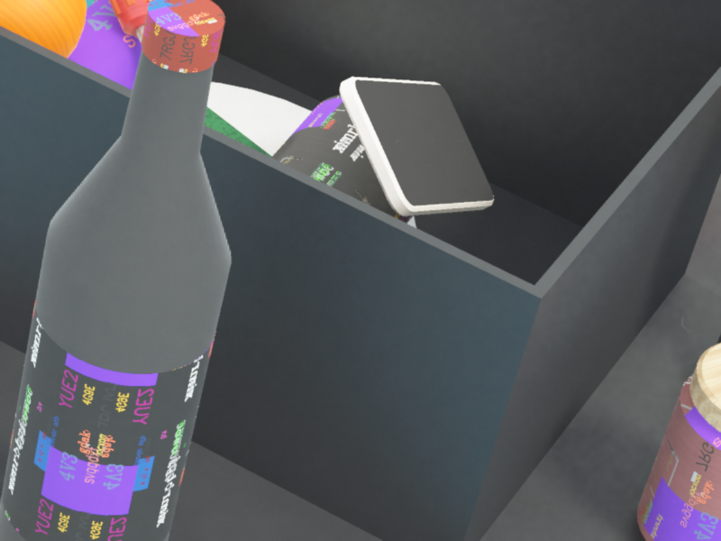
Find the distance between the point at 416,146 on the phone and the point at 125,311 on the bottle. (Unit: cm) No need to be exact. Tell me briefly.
Around 28 centimeters, point to point.

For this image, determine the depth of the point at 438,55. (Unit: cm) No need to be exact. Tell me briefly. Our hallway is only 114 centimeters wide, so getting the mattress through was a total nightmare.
About 149 centimeters from the camera.

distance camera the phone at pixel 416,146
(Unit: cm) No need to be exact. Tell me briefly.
Its depth is about 133 centimeters.

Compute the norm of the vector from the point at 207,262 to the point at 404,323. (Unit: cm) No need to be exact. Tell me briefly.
The distance is about 14 centimeters.

